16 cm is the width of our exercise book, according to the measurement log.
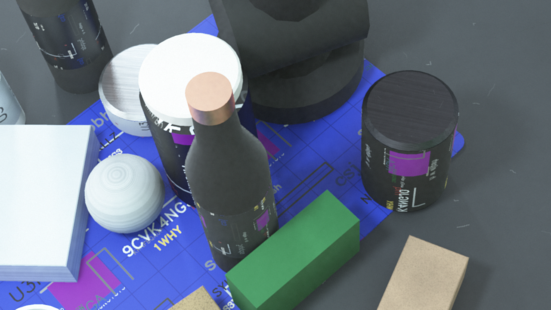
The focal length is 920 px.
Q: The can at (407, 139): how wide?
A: The true width of the can at (407, 139) is 7.1 cm.
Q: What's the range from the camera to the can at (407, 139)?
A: The distance from the camera to the can at (407, 139) is 69.2 cm.
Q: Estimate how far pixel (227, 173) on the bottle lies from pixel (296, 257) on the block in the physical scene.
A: The 3D distance between pixel (296, 257) on the block and pixel (227, 173) on the bottle comes to 11.3 cm.
